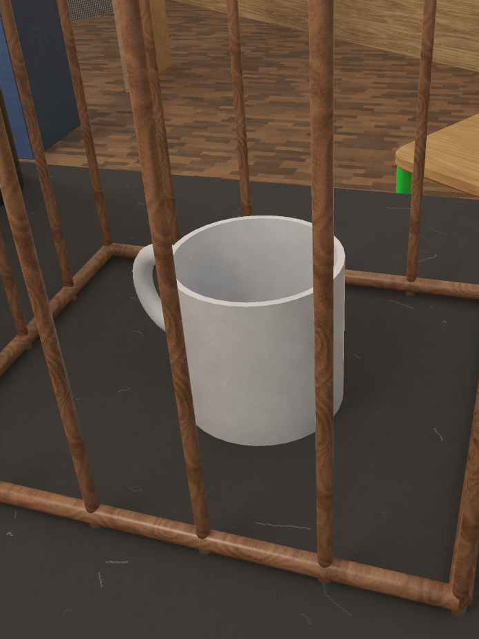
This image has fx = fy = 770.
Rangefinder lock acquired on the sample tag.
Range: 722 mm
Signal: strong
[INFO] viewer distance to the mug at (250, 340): 314 mm
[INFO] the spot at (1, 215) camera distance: 564 mm
